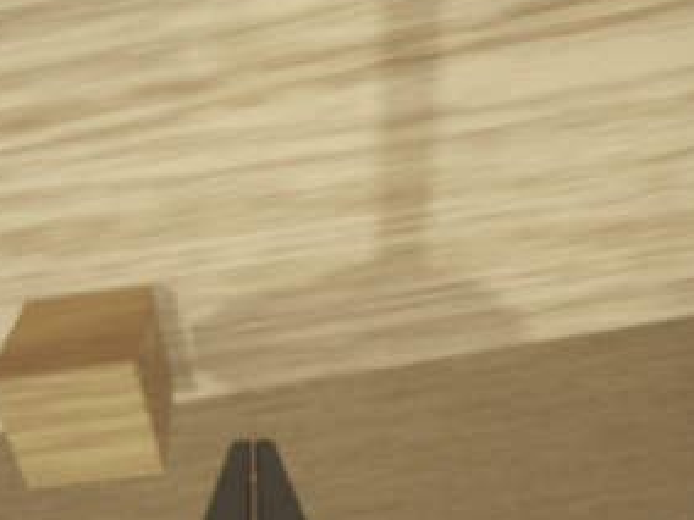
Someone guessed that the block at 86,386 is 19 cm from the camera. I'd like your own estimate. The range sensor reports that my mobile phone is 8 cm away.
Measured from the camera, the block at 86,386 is 16 cm away.
